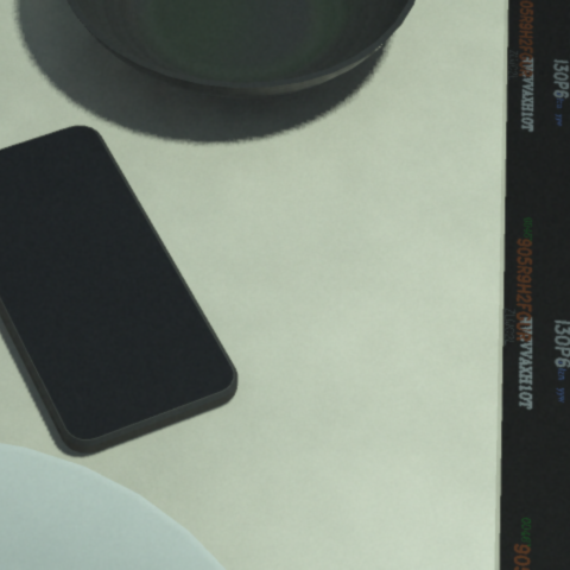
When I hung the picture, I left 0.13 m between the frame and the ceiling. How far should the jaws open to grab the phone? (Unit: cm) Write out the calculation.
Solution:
Depth: about 75.9 cm
Endpoints: (5, 325), (164, 246)
Apparent span = sqrt((164 - 5)^2 + (325 - 246)^2) = 178 px
Focal length: about 1910 px
Physical span = depth * apparent span / focal length = 75.9 * 178 / 1910 = 7.1 cm
